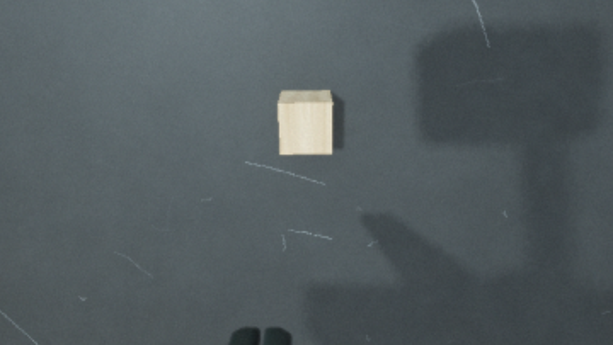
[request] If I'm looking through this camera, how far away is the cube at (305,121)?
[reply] 19.8 centimeters
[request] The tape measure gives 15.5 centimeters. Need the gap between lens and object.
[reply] 15.5 centimeters
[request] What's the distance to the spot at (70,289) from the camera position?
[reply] 21 centimeters
